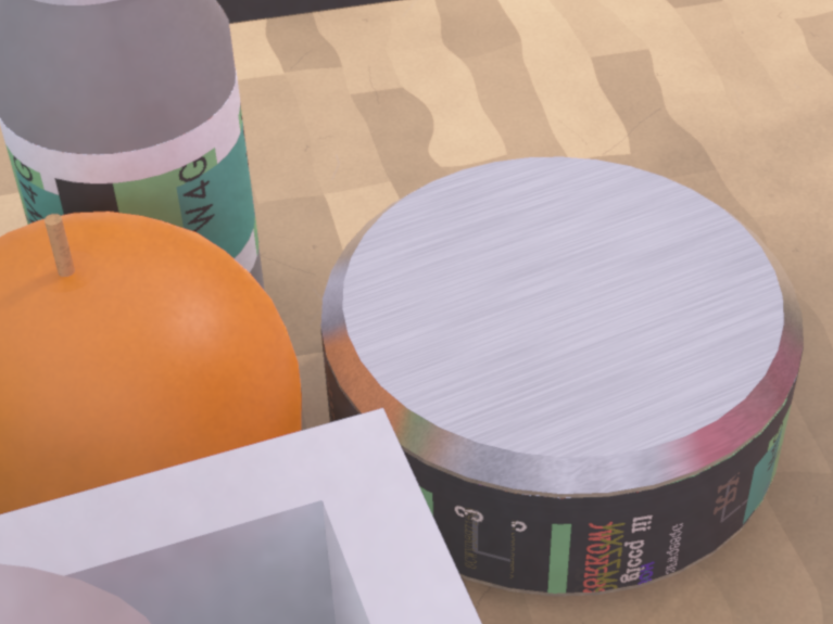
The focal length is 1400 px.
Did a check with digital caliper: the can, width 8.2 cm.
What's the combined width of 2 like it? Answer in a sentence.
That comes to 16.4 cm.
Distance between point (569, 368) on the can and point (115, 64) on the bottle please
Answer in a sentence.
The direct distance between point (569, 368) on the can and point (115, 64) on the bottle works out to 9.4 cm.
